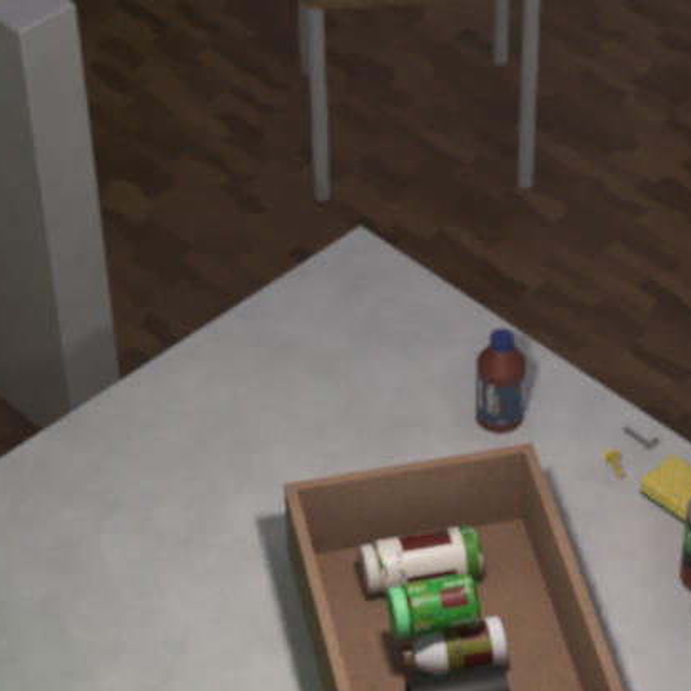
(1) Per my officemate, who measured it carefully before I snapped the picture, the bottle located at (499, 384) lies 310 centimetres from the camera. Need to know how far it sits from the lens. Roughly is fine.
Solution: 310 centimetres
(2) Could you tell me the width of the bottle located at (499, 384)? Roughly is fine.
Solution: roughly 6 centimetres
